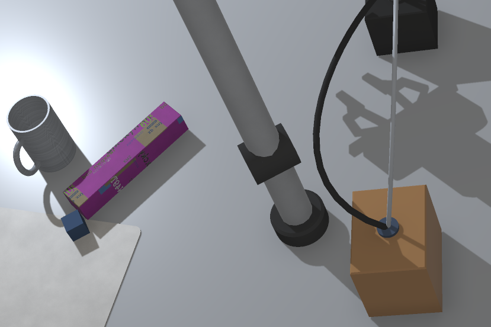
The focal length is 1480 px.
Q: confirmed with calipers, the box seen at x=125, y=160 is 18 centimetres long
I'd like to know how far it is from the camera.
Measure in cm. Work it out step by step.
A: Real size: about 18.0 cm (from the question)
Edge pixels: (74, 207), (177, 113)
Size in pixels = sqrt((177 - 74)^2 + (207 - 113)^2) = 139 px
Depth = focal length * real size / size in pixels = 1480 * 18.0 / 139 = 191.7 cm
